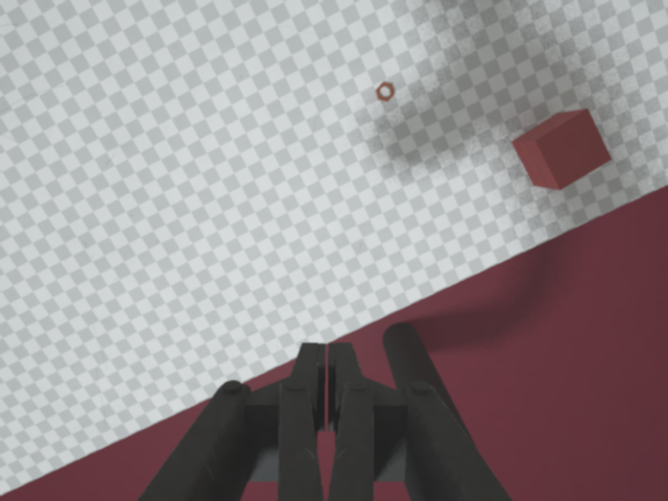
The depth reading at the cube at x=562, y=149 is 12 inches.
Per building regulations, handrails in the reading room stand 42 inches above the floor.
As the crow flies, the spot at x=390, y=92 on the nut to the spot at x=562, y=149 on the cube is 5 inches.
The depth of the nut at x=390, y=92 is 13 inches.
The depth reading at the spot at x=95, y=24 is 13 inches.
